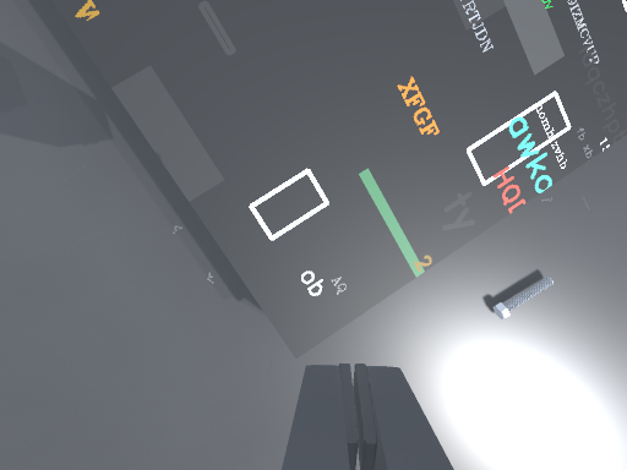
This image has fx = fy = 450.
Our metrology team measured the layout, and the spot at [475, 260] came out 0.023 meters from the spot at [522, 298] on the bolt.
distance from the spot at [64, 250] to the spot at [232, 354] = 0.061 meters.
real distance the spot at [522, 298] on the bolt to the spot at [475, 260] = 0.023 meters.
